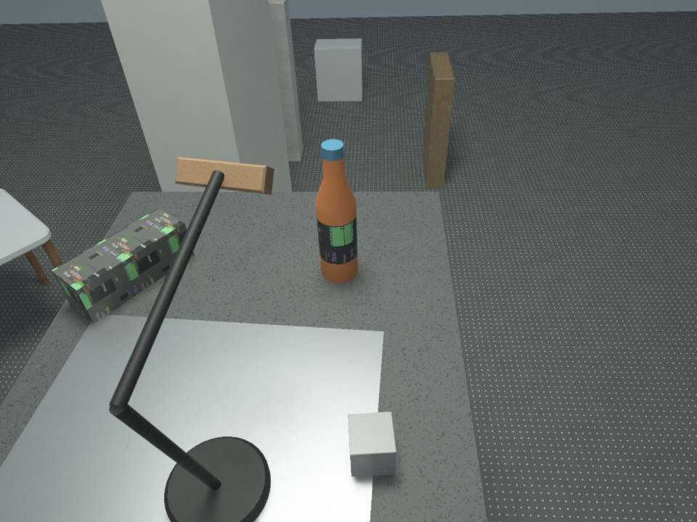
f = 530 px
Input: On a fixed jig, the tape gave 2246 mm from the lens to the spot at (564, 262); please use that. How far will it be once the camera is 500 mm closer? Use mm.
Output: 1746
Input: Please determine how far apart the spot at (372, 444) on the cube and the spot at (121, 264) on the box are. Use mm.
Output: 483
